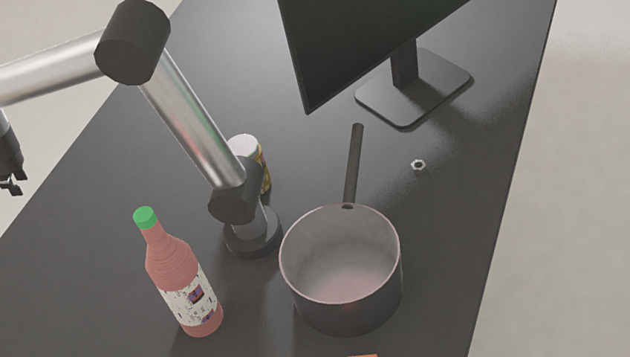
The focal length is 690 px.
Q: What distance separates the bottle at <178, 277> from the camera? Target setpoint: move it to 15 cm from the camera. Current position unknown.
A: 107.2 cm.
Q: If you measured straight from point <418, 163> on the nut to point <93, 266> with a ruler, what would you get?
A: 66.6 cm.
